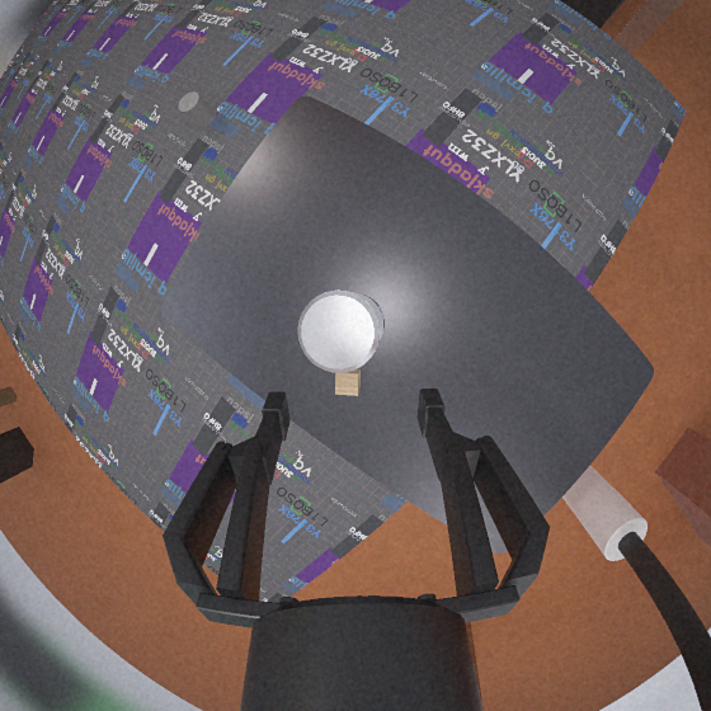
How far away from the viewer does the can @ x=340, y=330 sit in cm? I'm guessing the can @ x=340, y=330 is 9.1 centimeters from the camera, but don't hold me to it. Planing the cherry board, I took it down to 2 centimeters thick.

26.2 centimeters

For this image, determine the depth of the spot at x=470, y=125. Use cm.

32.7 centimeters

